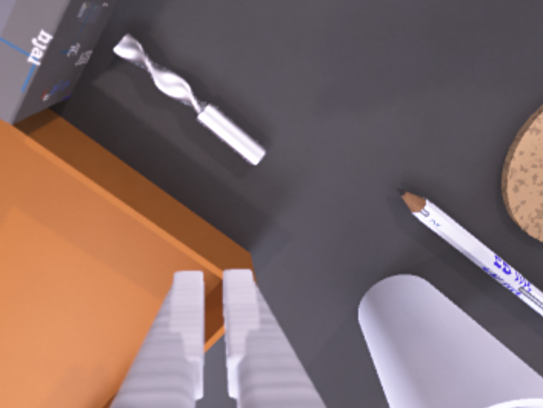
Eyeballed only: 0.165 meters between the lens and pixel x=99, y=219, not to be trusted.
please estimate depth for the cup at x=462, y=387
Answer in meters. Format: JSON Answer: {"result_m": 0.166}
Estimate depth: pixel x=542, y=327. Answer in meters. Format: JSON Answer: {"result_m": 0.27}
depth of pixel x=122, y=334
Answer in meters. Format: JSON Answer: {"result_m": 0.223}
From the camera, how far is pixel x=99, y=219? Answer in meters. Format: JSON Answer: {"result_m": 0.192}
